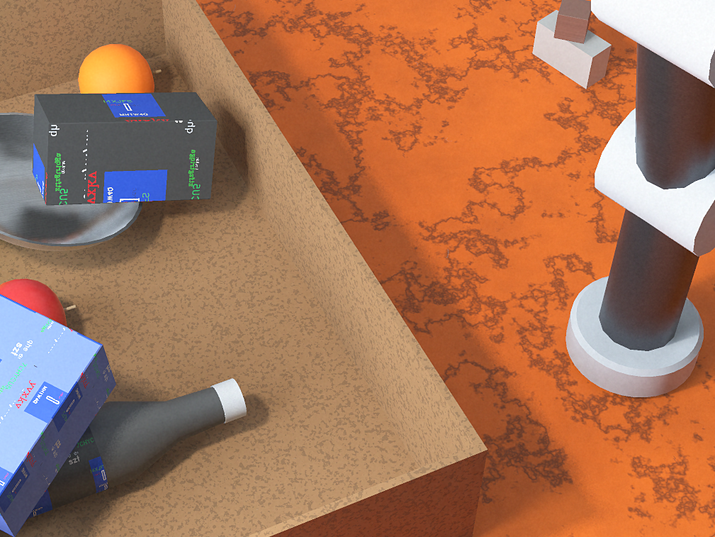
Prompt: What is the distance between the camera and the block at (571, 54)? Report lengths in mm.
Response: approximately 1389 mm

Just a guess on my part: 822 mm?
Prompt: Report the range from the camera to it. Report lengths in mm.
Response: approximately 1389 mm

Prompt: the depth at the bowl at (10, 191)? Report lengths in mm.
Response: approximately 1222 mm

